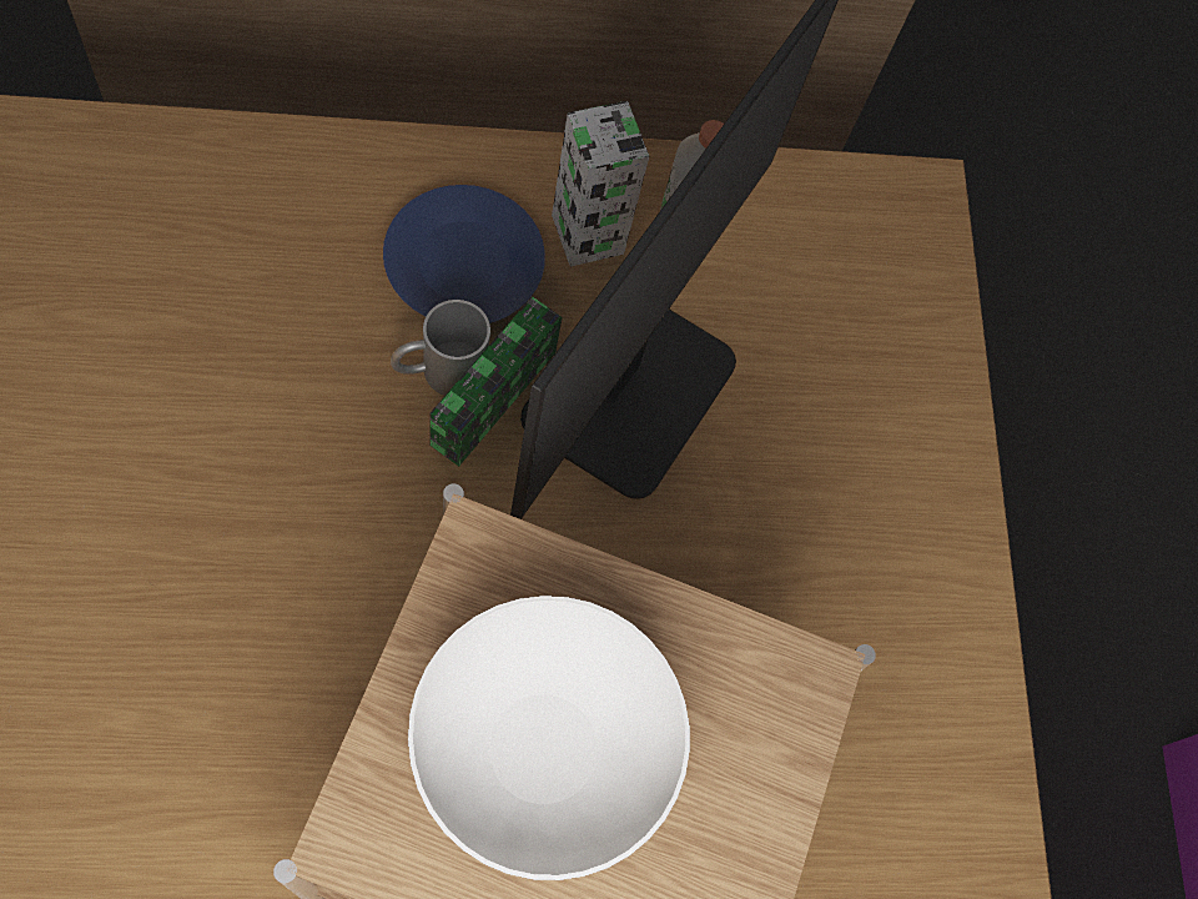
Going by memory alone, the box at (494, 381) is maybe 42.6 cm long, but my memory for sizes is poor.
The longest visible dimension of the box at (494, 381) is 19.1 cm.
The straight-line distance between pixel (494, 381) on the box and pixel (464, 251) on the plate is 22 cm.
